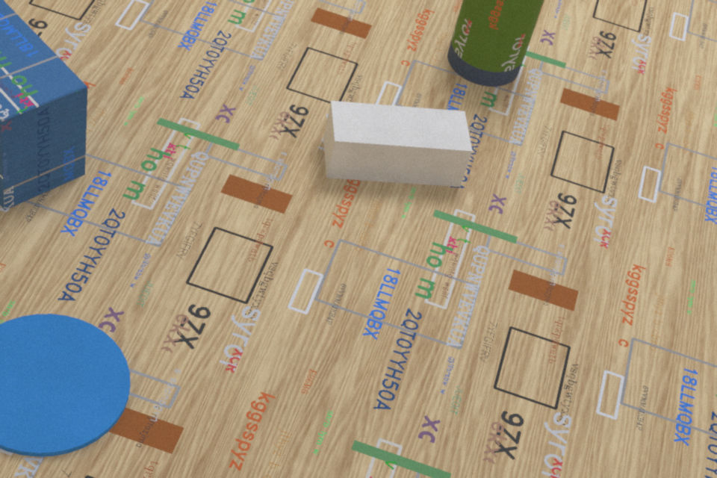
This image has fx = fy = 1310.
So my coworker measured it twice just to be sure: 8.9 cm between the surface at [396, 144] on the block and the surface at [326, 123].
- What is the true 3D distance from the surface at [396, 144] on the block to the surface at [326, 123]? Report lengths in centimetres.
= 8.9
